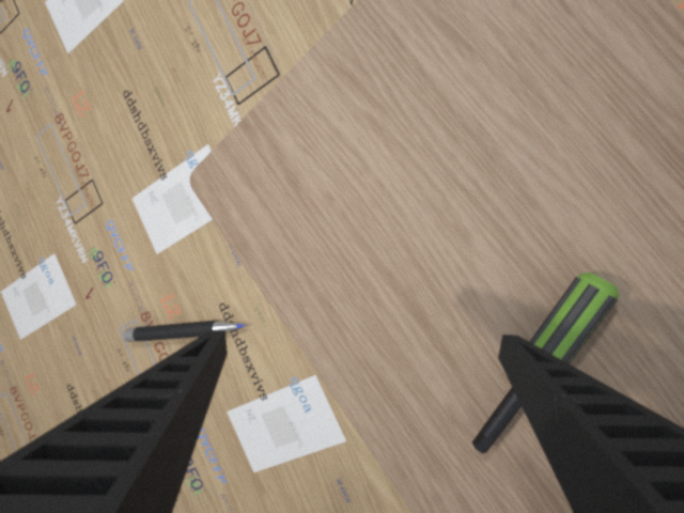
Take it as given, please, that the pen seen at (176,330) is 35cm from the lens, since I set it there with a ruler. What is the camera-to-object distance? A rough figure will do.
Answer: 35cm
